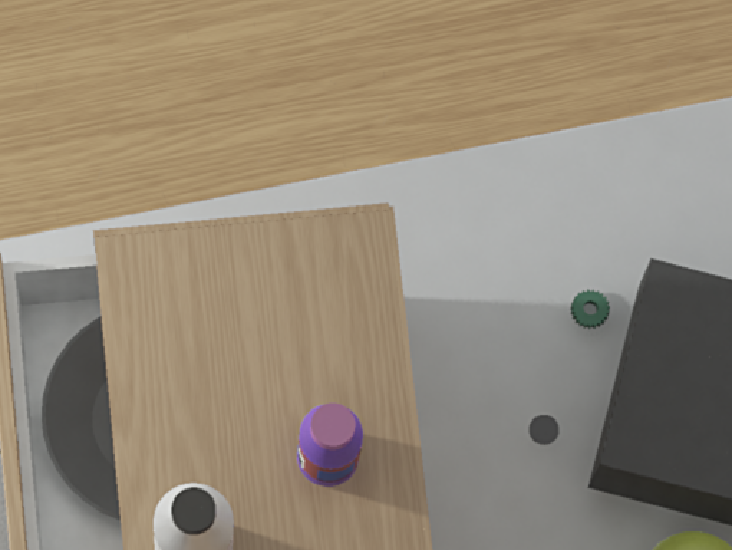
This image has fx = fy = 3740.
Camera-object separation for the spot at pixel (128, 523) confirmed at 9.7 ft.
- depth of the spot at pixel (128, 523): 9.7 ft
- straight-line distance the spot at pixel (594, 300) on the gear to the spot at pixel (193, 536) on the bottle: 2.1 ft
